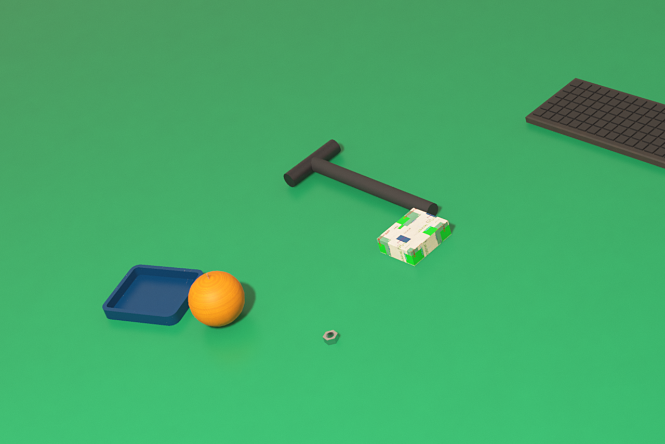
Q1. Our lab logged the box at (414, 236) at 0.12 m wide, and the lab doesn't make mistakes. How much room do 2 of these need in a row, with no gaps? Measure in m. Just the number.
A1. 0.24

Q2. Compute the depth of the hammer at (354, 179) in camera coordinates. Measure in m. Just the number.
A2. 3.06

